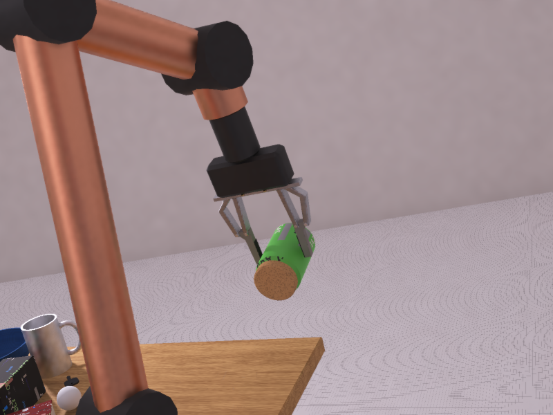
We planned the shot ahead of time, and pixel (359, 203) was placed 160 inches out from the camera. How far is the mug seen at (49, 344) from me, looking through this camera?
Approximately 45.2 inches

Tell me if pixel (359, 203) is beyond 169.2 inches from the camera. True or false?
False

